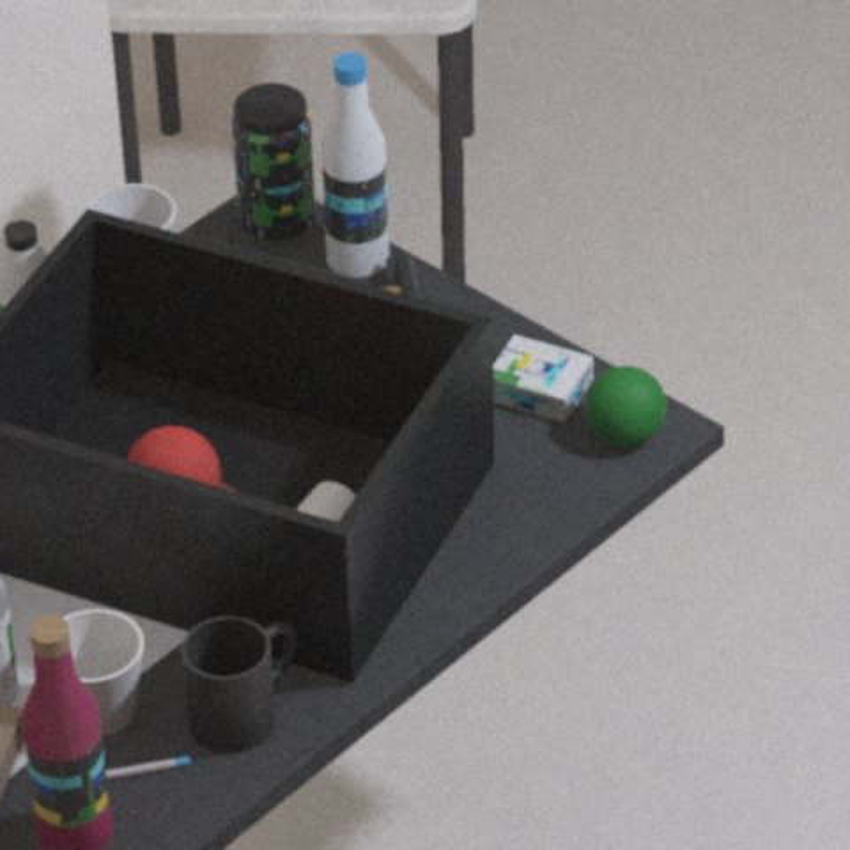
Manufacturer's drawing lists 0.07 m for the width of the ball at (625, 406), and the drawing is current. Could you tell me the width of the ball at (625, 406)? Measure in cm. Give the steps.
Physical span = 7.0 cm (given)
So the width is 7.0 cm.
